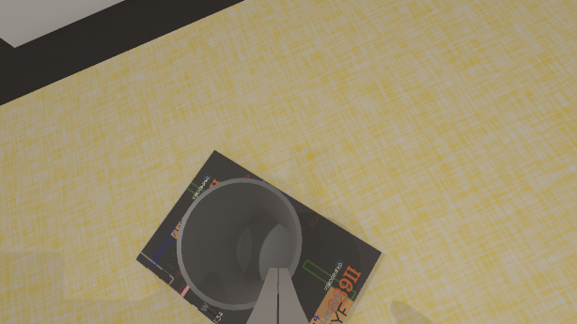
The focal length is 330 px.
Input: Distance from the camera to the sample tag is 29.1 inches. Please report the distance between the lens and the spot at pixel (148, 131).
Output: 13.8 inches
